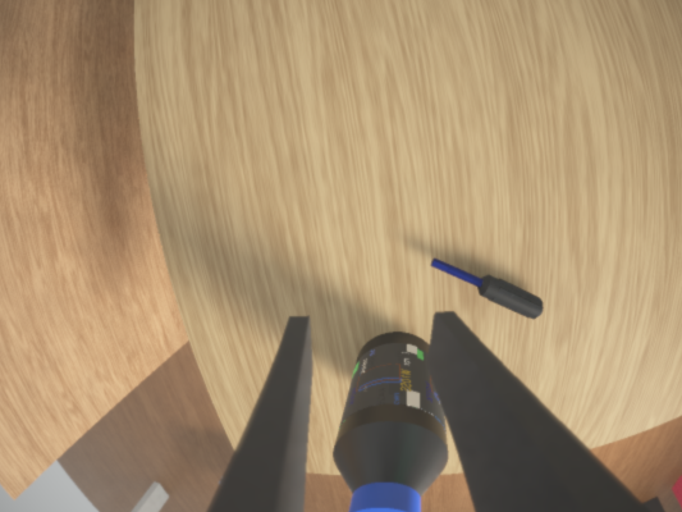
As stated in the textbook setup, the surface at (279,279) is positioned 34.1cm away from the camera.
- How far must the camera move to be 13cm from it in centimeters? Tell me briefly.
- Going by the figure you gave, it's 21.1cm.
